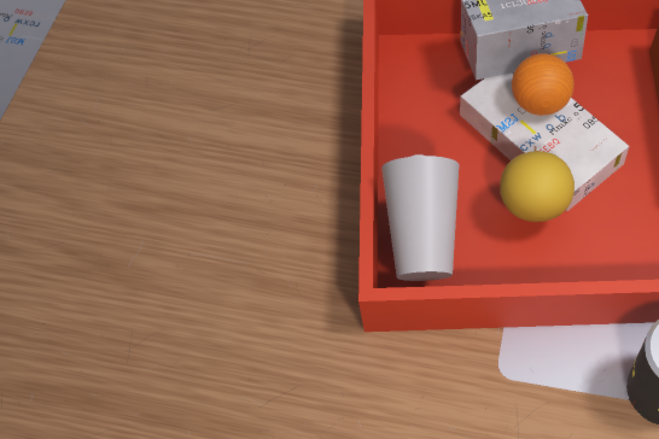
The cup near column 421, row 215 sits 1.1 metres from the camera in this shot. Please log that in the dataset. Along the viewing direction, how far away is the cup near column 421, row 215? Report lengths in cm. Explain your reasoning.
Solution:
Depth ≈ 110.0 cm, as given
Answer: 110.0 cm
